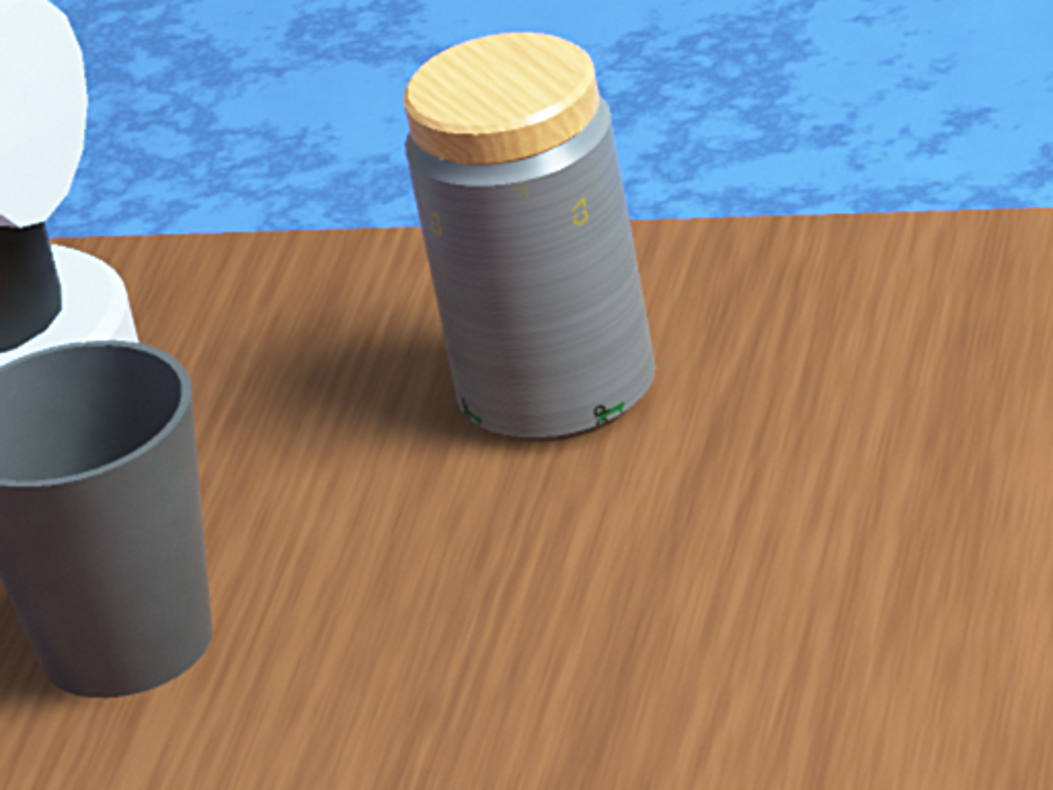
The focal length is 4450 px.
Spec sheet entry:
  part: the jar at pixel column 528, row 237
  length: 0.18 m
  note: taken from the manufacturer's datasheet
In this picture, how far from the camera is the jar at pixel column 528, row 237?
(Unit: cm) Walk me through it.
Physical span = 18.0 cm (from the question)
Edges: (487, 38), (571, 436)
Apparent span = sqrt((571 - 487)^2 + (436 - 38)^2) = 407 px
Depth = focal length * physical span / apparent span = 4450 * 18.0 / 407 = 196.8 cm
